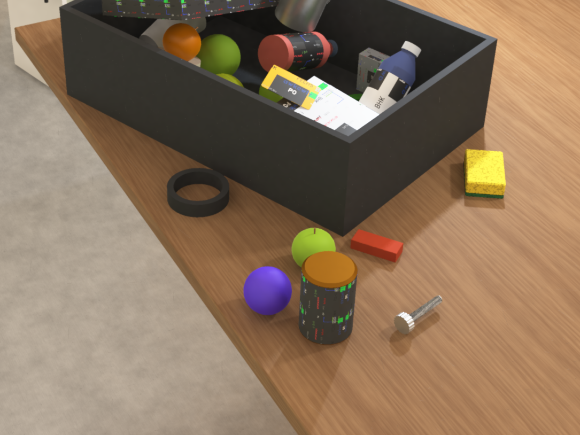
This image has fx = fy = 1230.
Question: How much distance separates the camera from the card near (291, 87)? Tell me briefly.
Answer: I'd say 1.95 metres.

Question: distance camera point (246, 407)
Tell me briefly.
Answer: Maybe 2.55 metres.

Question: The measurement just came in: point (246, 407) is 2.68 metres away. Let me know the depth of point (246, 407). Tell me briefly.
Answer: The camera is 2.68 metres from point (246, 407).

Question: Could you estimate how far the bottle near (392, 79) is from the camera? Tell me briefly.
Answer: 2.07 metres from the camera.

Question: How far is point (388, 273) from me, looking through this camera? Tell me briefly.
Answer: That's 1.87 metres.

